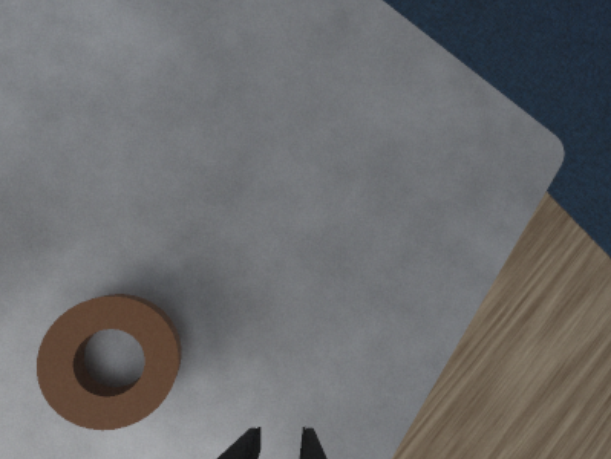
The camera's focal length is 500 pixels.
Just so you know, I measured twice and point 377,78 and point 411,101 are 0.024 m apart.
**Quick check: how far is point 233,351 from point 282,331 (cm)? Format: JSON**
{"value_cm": 2.8}

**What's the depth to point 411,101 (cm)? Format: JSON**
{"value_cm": 29.6}

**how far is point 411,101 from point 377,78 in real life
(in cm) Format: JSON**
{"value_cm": 2.4}

